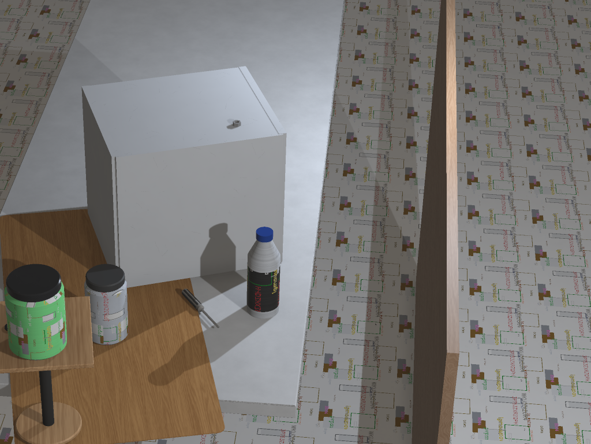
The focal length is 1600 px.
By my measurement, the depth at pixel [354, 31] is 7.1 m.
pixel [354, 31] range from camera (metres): 7.1
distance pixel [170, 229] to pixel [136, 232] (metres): 0.08
